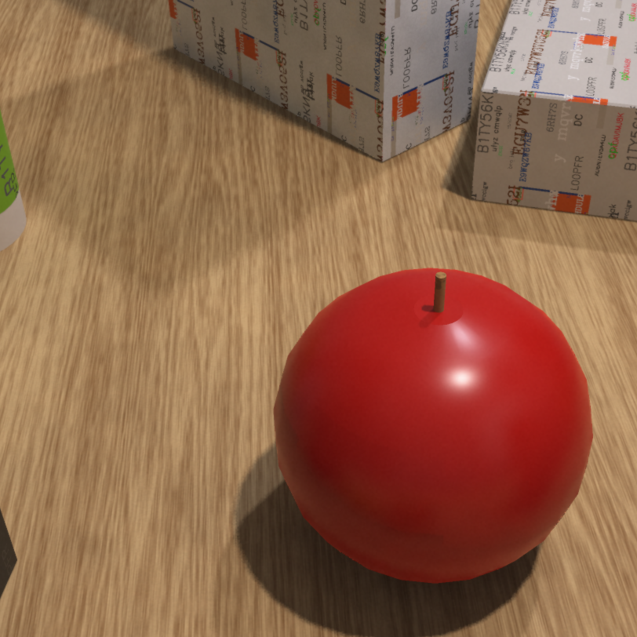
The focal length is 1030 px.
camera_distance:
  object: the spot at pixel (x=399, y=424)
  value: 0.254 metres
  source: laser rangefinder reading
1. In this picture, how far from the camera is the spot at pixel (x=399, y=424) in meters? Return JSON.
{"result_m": 0.254}
